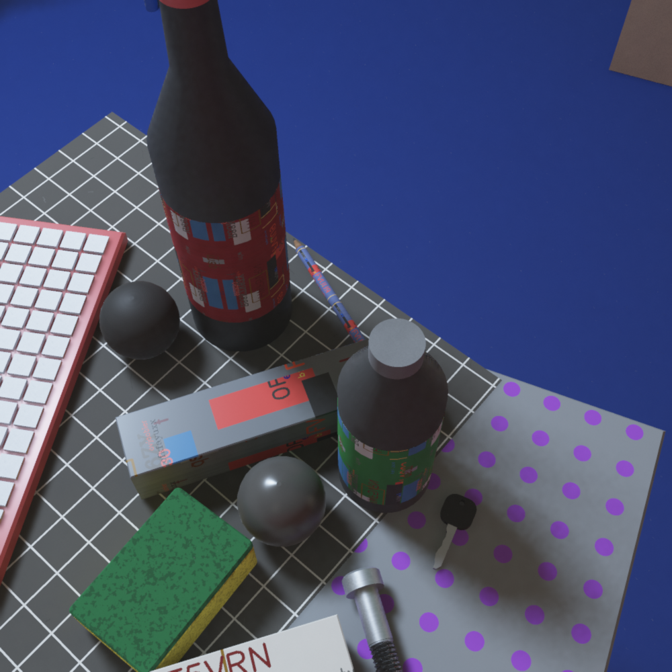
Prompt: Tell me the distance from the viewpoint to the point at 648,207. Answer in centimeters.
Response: 159 centimeters

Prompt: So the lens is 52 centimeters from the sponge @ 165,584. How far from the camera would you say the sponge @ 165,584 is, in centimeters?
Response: 52 centimeters

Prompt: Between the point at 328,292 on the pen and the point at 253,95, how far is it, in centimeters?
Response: 21 centimeters

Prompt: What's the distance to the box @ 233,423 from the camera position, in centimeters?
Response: 57 centimeters

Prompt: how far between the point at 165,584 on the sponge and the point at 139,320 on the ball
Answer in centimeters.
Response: 18 centimeters

